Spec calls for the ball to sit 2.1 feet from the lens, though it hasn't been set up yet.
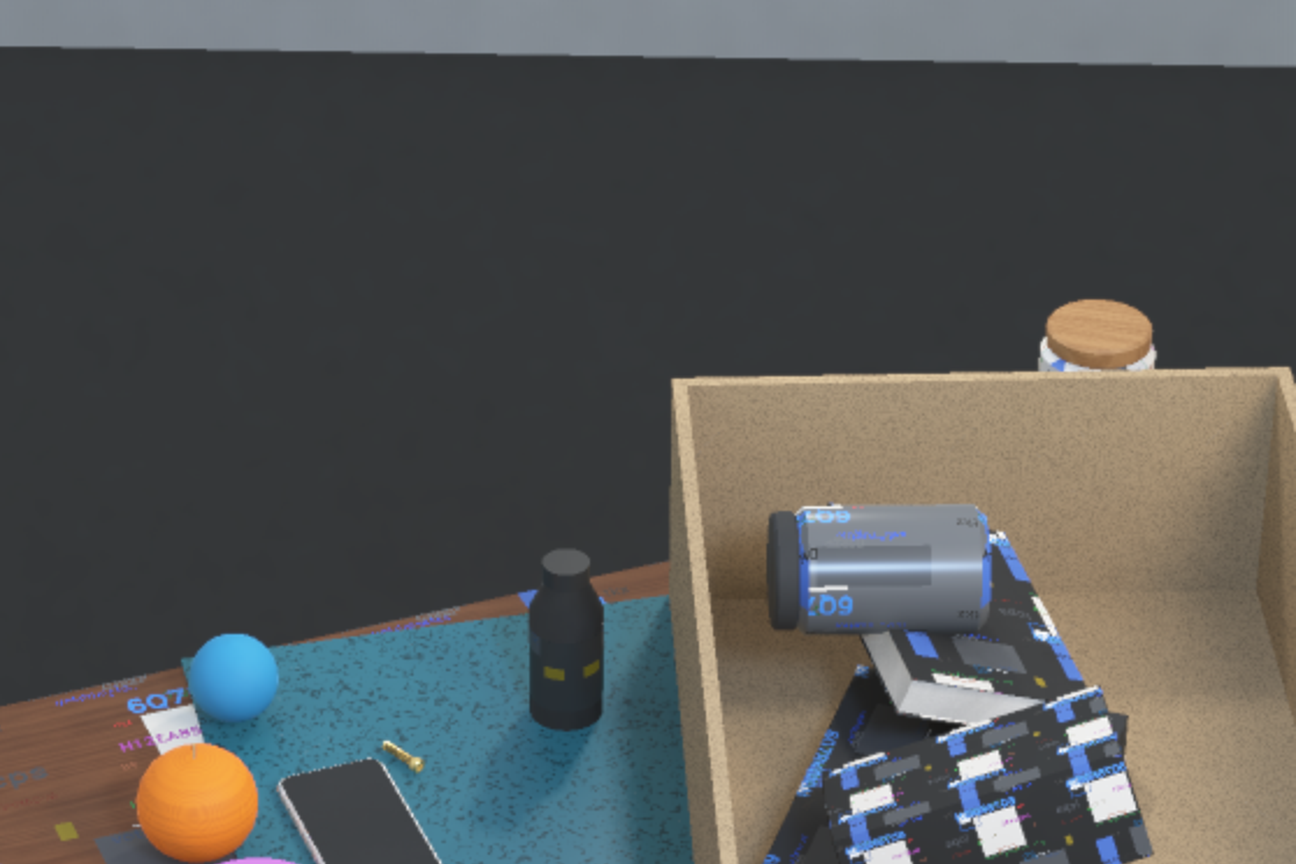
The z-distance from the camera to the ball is 9.4 feet.
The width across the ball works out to 0.2 feet.
